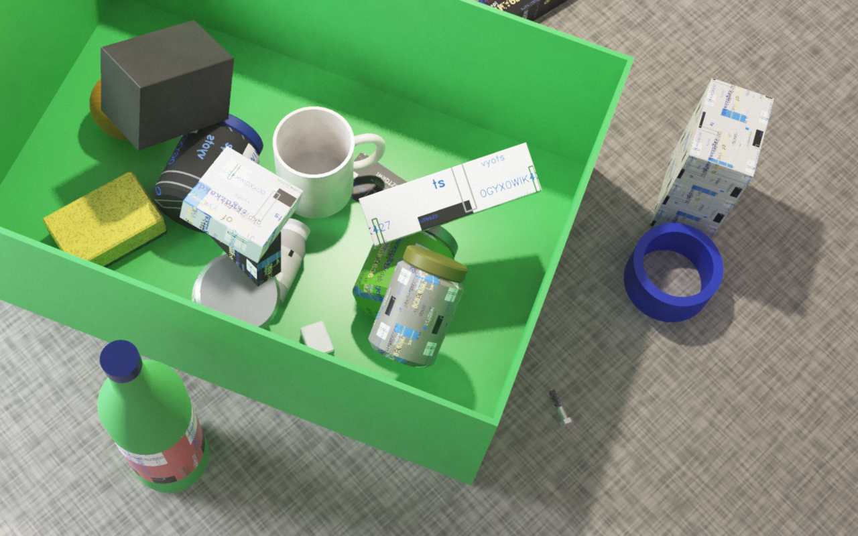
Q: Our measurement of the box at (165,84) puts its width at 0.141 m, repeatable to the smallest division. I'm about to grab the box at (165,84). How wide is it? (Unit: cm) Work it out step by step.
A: True size = 14.1 cm (as stated)
No estimate is needed, so the answer is 14.1 cm.
